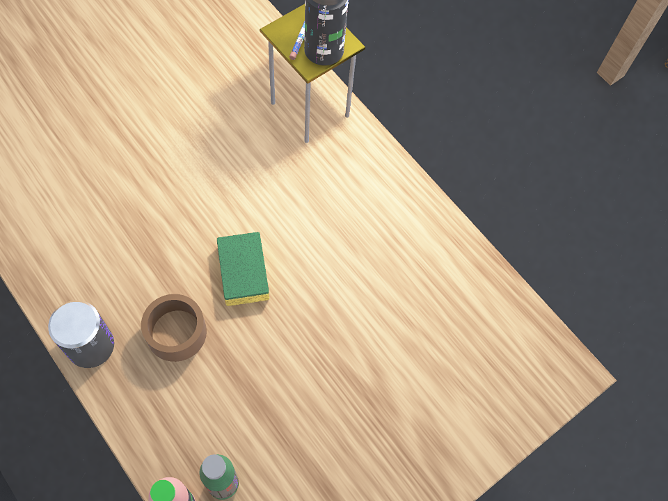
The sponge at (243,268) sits 126cm from the camera.
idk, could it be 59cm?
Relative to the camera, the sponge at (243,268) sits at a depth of 126cm.
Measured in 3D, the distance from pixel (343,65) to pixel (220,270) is 142cm.
